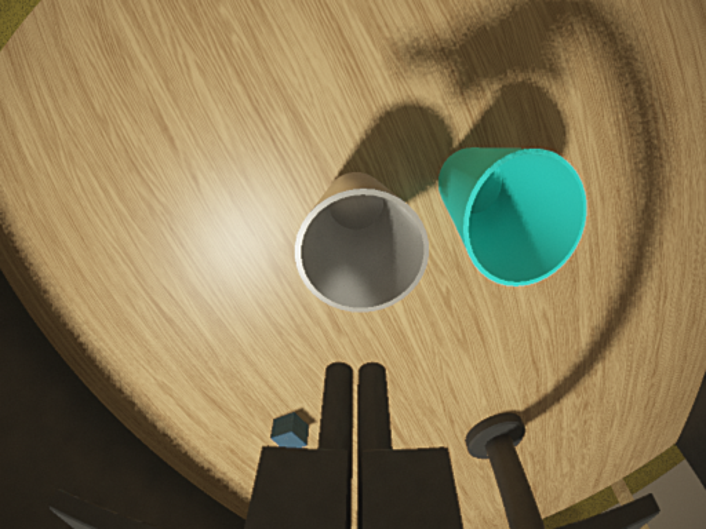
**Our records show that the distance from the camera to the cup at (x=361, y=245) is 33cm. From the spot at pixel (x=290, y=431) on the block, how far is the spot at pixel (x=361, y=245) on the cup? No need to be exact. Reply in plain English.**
30cm

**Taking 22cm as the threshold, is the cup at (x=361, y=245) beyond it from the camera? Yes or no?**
Yes

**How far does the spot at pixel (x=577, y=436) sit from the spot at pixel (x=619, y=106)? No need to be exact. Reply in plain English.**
I get 63cm.

